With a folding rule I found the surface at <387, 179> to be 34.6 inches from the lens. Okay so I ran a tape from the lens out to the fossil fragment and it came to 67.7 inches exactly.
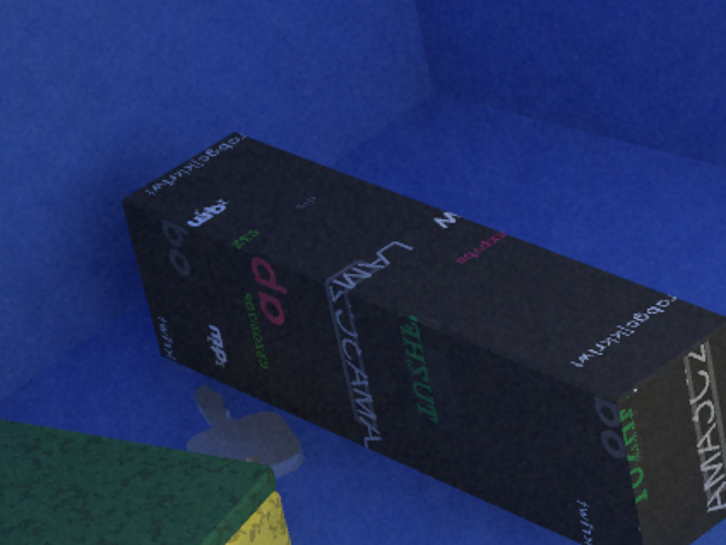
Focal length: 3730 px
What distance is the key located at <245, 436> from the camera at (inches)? 31 inches
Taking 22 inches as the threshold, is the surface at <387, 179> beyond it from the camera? Yes
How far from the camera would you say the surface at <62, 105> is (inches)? 32.3 inches
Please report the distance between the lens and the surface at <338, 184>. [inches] 31.3 inches
